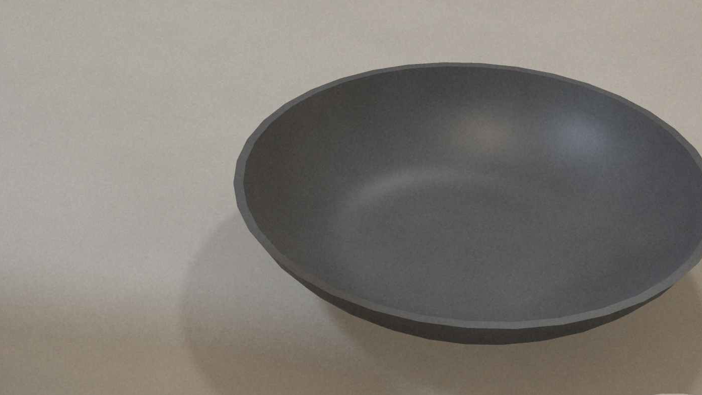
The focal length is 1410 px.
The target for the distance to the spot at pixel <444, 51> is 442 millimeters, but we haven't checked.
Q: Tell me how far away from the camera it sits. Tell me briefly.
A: Estimated at 580 millimeters.
